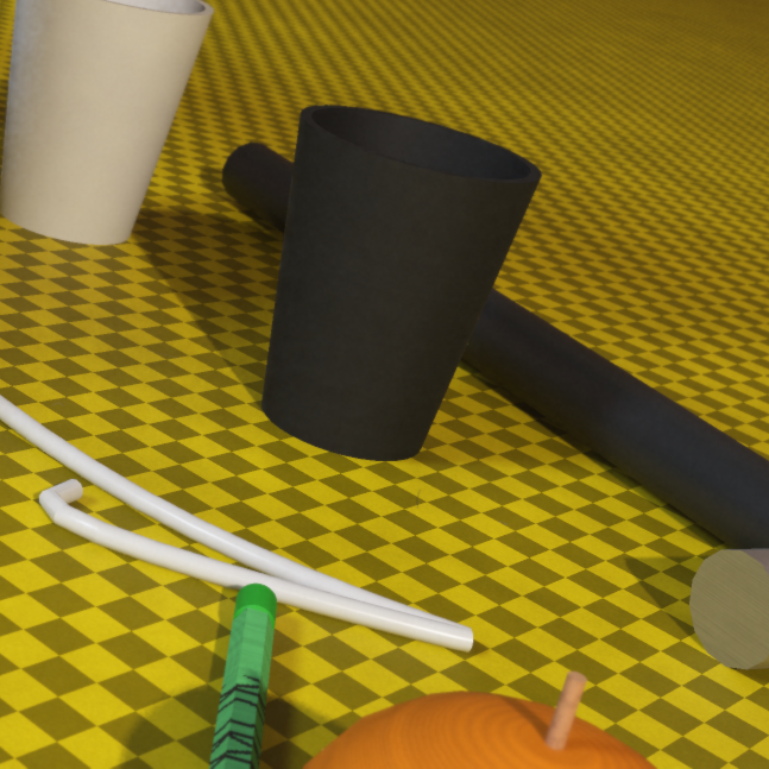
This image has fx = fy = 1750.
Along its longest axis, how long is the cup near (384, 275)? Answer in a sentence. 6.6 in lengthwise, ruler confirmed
The span of the cup near (384, 275) along its longest direction is 6.6 in.
